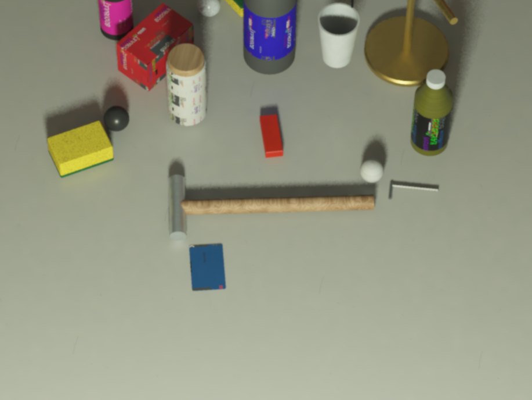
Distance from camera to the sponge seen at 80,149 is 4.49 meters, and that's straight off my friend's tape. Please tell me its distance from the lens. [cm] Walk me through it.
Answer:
Distance = 449.0 cm, as given
No estimate is needed, so the answer is 449.0 cm.
